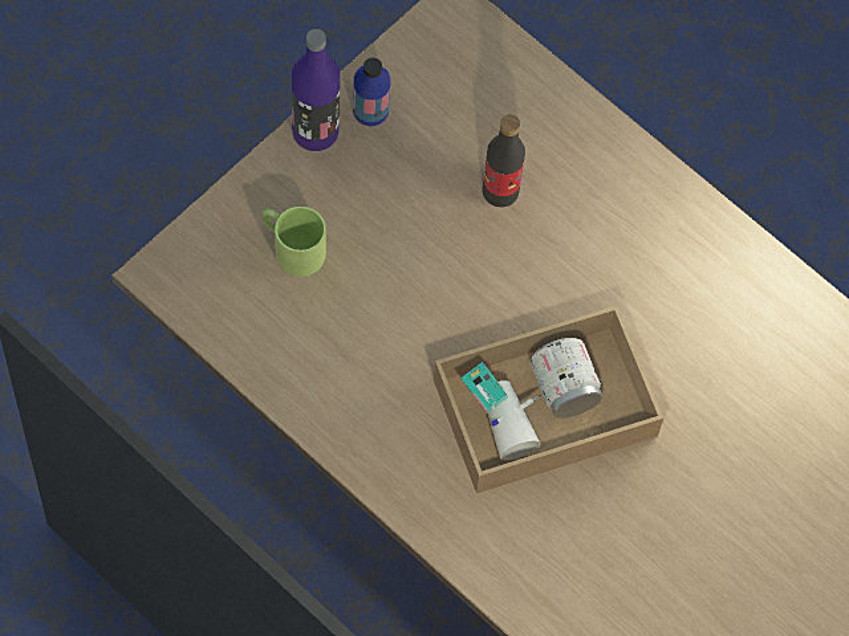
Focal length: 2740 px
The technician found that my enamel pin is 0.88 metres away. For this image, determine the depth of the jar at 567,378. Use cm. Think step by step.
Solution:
Actual span ≈ 8.8 cm
Edges: (540, 388), (593, 367)
Apparent span = √((593 - 540)² + (388 - 367)²) = 57 px
Distance from the camera = focal length × actual span / apparent span = 2740 × 8.8 / 57 = 423.0 cm
